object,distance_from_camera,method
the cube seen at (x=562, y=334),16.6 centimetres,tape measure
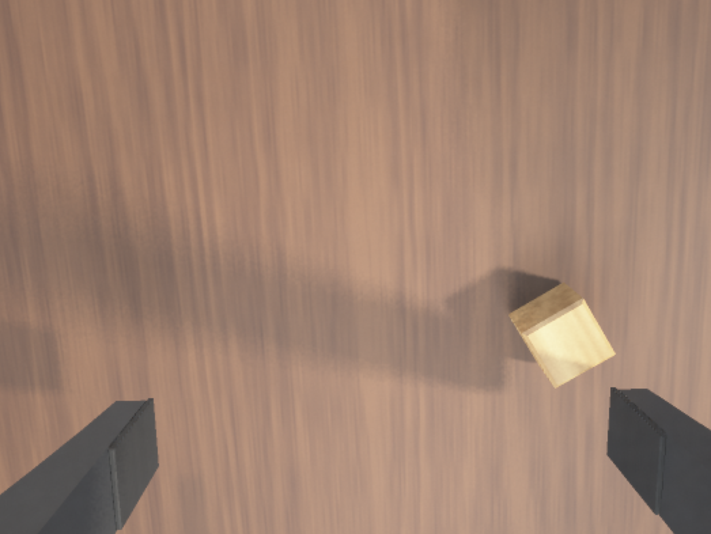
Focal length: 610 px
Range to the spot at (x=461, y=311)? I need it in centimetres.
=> 18.5
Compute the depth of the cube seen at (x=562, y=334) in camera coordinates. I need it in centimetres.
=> 16.6
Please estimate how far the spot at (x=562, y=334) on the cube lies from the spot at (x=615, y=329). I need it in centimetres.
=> 3
